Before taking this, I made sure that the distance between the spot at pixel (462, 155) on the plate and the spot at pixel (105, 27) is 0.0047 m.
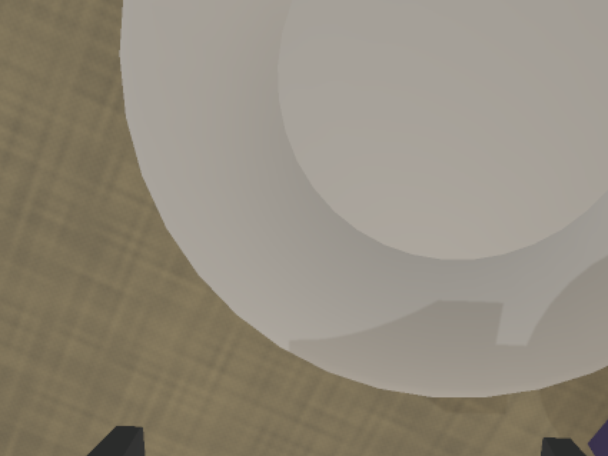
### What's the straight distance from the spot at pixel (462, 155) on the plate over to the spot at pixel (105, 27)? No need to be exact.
That 0.0047 m doesn't fit this picture. I'd estimate 0.1 m.

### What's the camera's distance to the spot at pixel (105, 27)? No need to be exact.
The camera is 0.17 m from the spot at pixel (105, 27).

